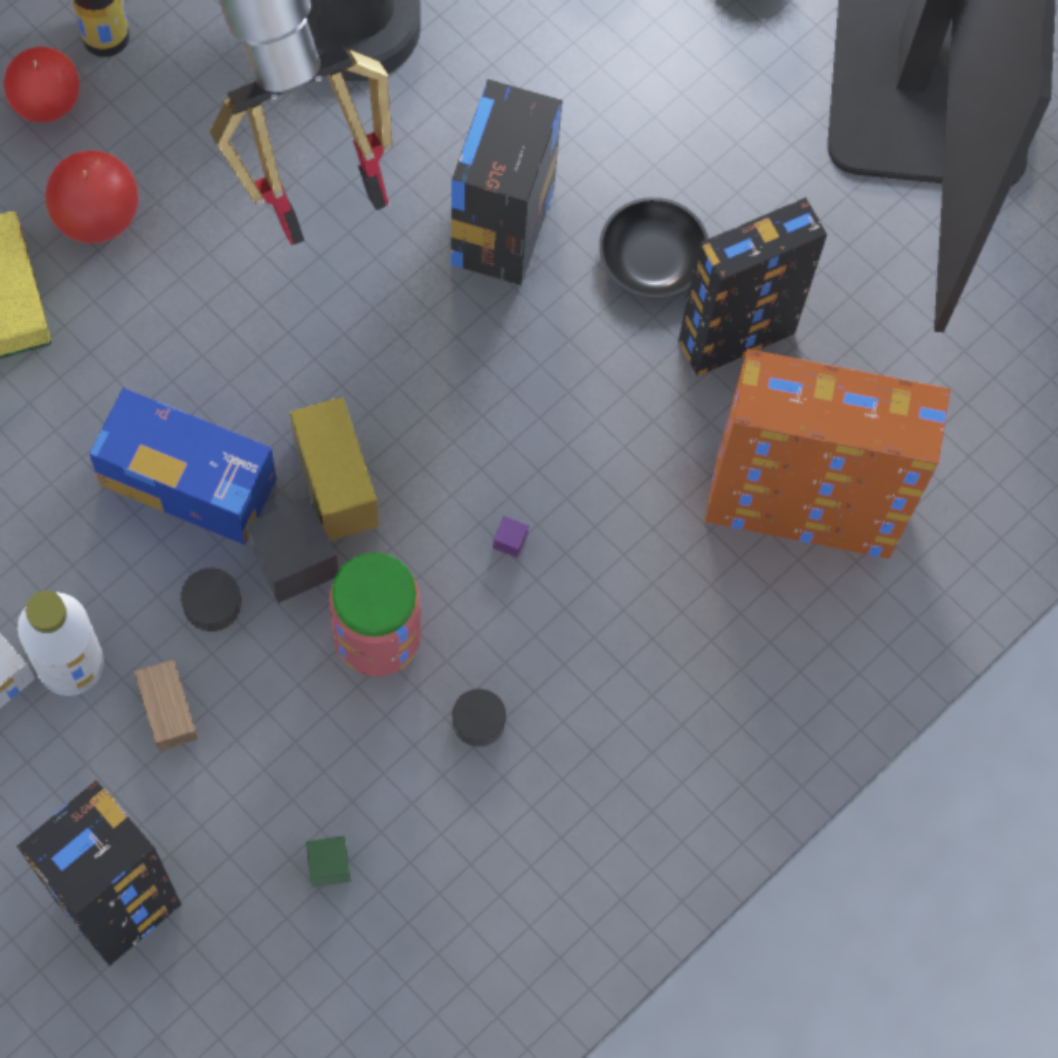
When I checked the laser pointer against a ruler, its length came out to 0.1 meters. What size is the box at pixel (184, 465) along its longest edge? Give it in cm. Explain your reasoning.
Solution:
Depth ~ 207.9 cm
Edge pixels: (101, 432), (265, 499)
Size in pixels = sqrt((265 - 101)**2 + (499 - 432)**2) = 177 px
Focal length ~ 2600 px
True size = depth * size in pixels / focal length = 207.9 * 177 / 2600 = 14.2 cm
